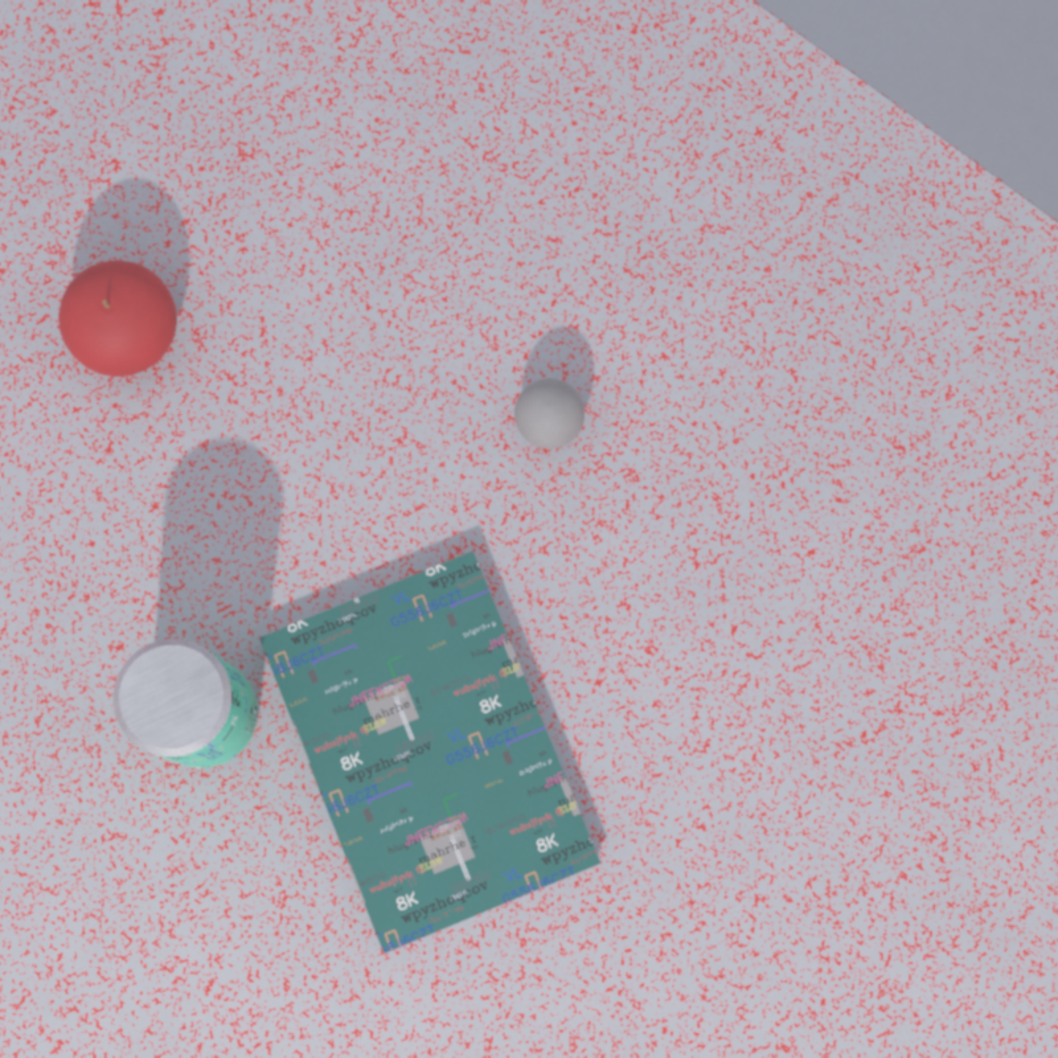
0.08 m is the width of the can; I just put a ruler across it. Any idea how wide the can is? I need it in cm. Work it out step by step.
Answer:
Actual size: about 8.0 cm, as given
No estimate is needed, so the answer is 8.0 cm.
